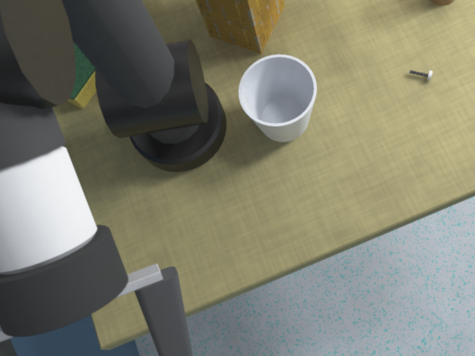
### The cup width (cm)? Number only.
8.9

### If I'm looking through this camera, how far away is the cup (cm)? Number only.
69.6

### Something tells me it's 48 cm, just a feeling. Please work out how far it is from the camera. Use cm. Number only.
69.6

